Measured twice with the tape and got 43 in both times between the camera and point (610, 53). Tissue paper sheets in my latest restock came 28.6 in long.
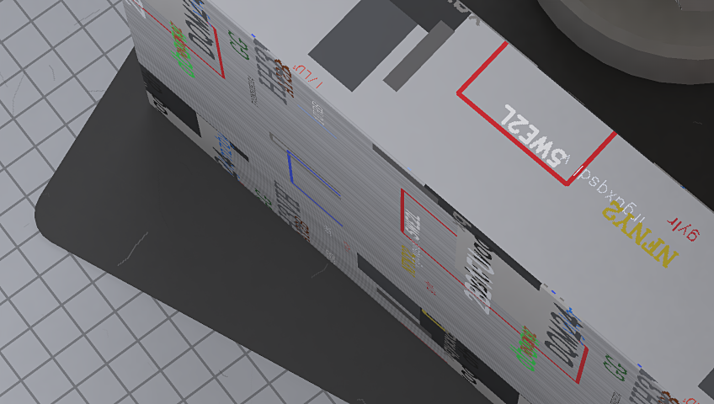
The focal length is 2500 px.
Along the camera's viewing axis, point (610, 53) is 43 in out.
